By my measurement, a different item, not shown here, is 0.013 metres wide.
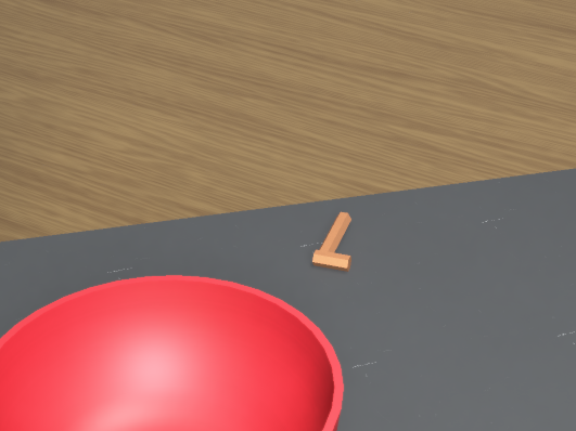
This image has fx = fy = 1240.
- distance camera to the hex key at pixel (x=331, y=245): 0.569 metres
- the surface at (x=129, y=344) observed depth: 0.477 metres
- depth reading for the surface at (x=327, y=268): 0.564 metres
